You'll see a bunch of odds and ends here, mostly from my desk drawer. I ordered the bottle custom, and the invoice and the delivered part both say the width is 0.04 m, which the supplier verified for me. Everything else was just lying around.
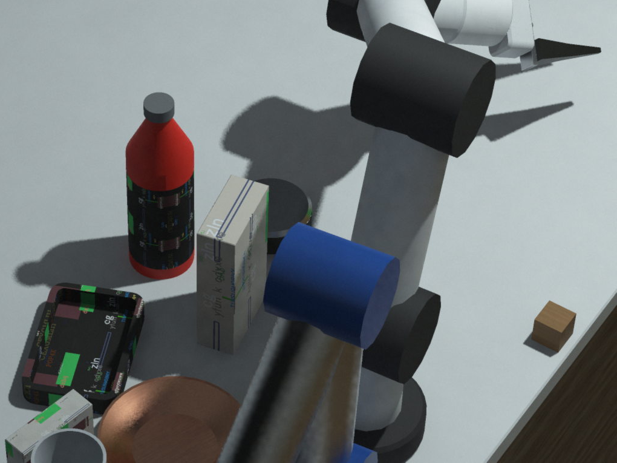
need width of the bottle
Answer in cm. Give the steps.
Real size = 4.0 cm, as given
Answer: 4.0 cm
